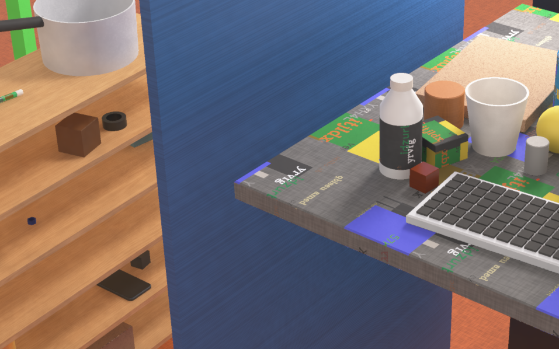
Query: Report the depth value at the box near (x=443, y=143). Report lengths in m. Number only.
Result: 1.7
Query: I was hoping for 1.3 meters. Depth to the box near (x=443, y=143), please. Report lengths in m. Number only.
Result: 1.7
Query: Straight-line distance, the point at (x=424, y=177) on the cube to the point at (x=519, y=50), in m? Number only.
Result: 0.4
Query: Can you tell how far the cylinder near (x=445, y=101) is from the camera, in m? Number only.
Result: 1.8
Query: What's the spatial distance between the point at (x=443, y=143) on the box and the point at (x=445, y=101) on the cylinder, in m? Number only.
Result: 0.1
